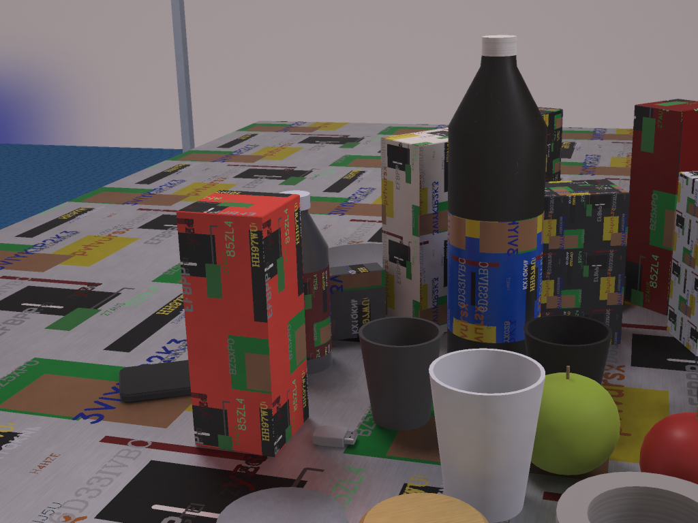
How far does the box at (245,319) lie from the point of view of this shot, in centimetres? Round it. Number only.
73

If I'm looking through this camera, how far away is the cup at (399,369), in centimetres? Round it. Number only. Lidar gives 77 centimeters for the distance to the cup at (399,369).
77

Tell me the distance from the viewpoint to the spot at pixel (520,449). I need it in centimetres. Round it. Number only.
64

